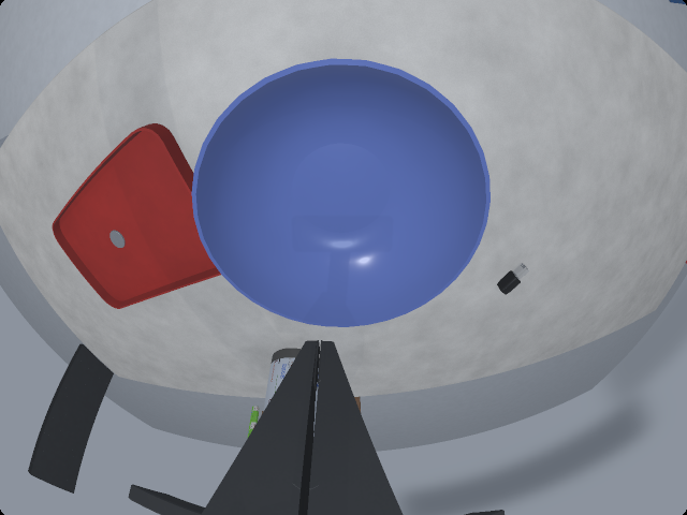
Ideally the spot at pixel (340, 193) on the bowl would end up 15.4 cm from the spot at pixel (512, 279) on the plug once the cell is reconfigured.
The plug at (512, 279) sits 24 cm from the camera.
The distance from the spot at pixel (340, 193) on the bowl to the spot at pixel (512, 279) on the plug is 19.9 cm.
